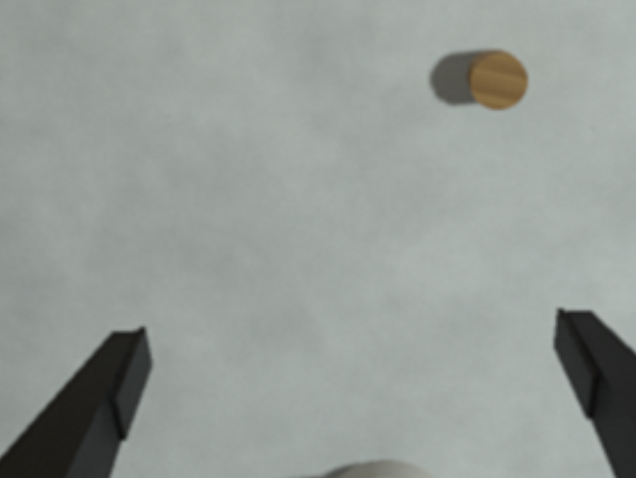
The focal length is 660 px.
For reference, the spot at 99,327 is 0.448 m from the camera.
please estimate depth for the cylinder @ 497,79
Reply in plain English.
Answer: That's 0.325 m.
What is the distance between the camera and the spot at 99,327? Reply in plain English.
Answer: 0.448 m.
